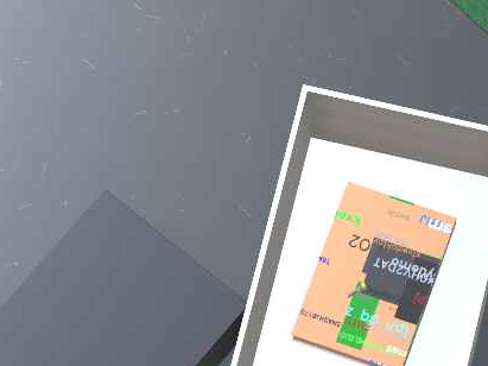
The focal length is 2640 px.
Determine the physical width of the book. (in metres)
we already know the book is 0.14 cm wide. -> 0.14 cm can't be right. It looks like about 0.14 metres.
